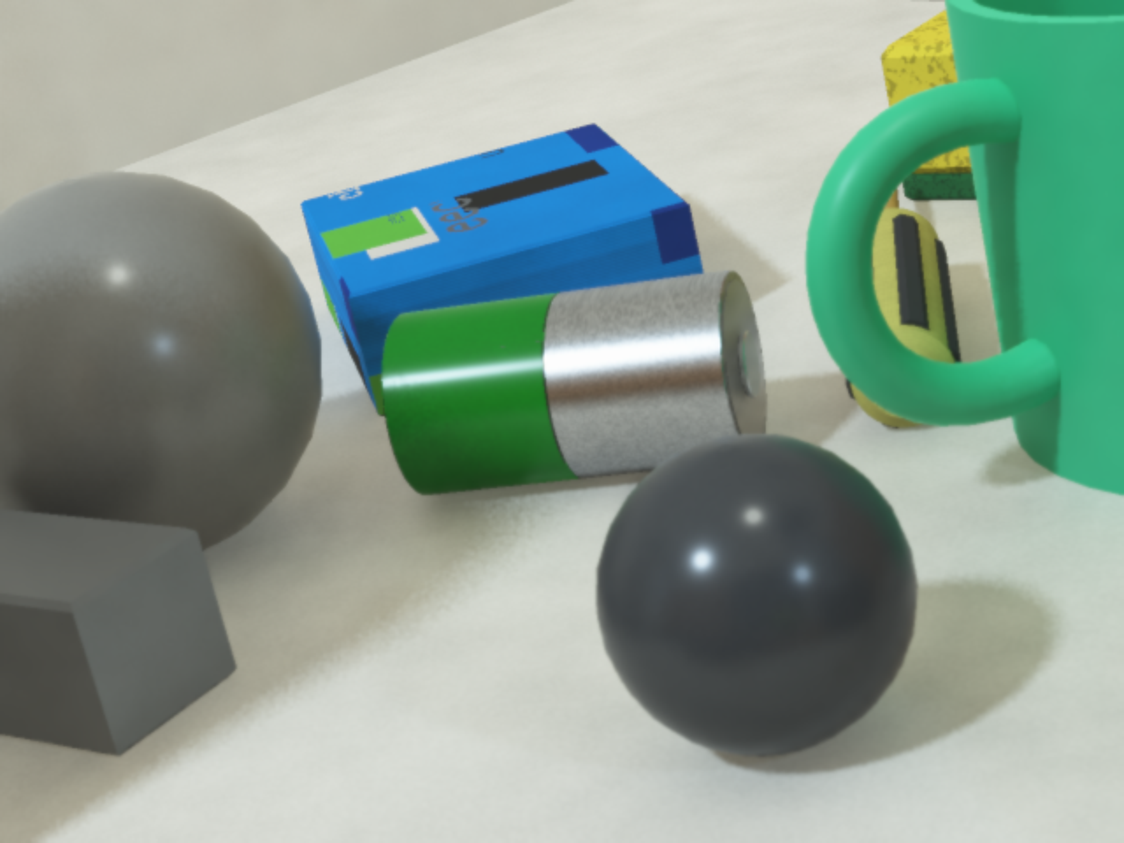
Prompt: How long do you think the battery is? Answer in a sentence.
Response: Along its longest axis, the battery measures 66mm.

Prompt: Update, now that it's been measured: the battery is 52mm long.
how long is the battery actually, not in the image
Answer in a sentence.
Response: The true length of the battery, not its pixel size, is 52mm.

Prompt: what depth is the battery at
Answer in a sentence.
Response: The distance from the camera to the battery is 328mm.

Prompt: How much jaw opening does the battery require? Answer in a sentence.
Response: The battery has a width of 25mm.

